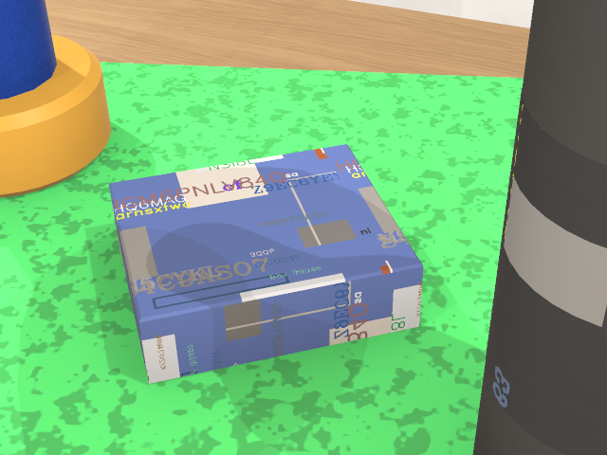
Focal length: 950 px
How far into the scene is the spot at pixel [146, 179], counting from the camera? Maybe 33 centimetres.
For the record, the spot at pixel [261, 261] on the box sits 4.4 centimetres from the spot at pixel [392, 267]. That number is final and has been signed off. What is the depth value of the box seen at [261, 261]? 32 centimetres from the camera.
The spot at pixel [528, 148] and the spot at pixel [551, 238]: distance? 2 centimetres
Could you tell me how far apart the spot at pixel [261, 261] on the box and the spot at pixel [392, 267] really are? It comes to 4.4 centimetres.
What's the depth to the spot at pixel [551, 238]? The depth is 20.6 centimetres.
